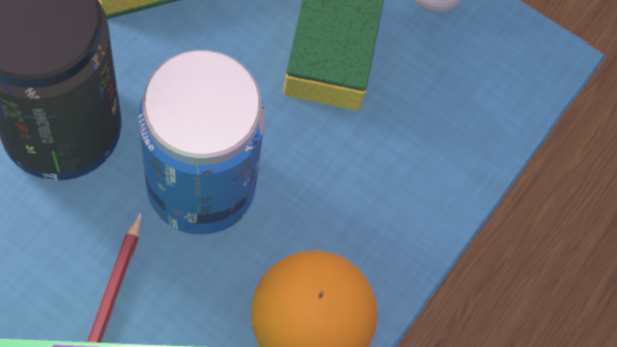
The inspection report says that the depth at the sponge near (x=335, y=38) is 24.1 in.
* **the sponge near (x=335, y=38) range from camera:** 24.1 in.
